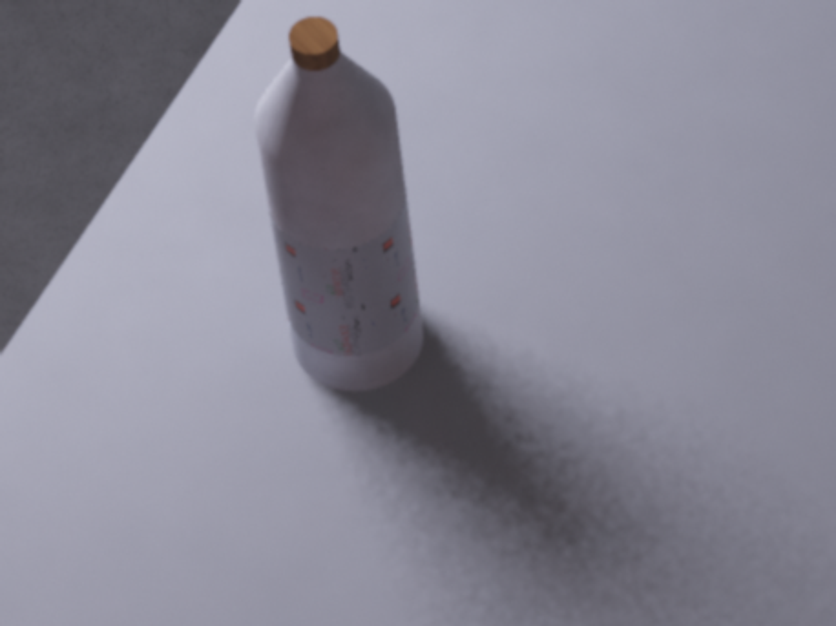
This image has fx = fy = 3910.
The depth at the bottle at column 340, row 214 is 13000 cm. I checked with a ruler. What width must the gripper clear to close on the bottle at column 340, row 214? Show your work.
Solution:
13000 cm can't be right, so I'll go by the picture.
Distance from the camera ≈ 246.0 cm
Endpoints: (271, 214), (406, 191)
Span in the image = √((406 - 271)² + (214 - 191)²) = 137 px
Actual span = distance from the camera · span in the image / focal length = 246.0 · 137 / 3910 = 8.6 cm
